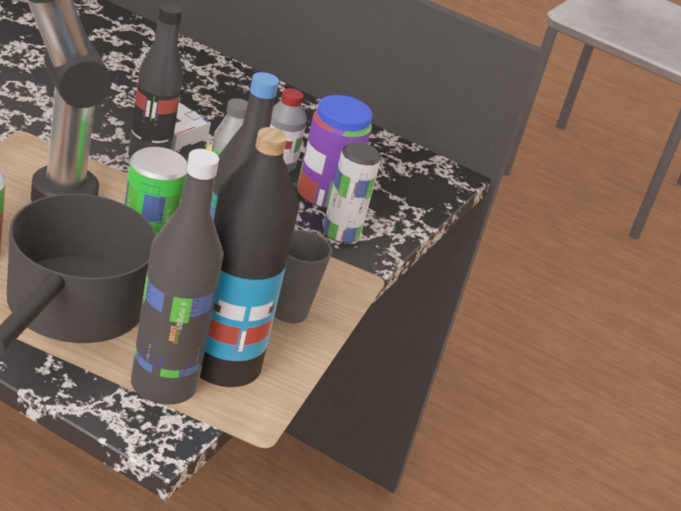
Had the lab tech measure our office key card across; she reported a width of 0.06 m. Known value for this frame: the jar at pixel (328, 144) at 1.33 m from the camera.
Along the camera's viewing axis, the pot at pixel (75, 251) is 1.21 m out.
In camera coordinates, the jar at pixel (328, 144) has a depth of 1.33 m.
